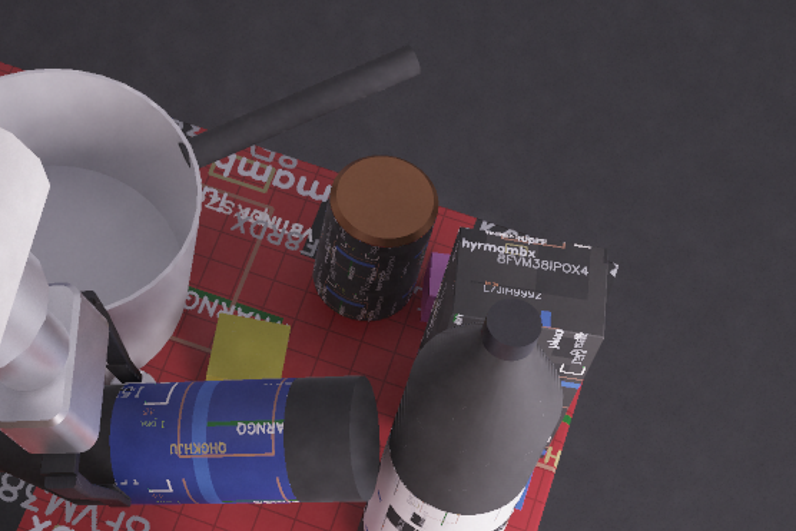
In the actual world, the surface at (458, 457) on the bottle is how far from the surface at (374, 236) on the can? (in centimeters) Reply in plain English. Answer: 24.9 cm
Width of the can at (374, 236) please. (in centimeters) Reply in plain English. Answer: 7.1 cm
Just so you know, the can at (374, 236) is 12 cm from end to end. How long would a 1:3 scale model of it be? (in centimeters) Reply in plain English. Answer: It works out to 4 cm.
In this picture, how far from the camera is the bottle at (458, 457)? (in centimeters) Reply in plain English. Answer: 108 cm.
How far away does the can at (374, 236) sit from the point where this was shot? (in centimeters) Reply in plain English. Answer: The camera is 128.2 cm from the can at (374, 236).
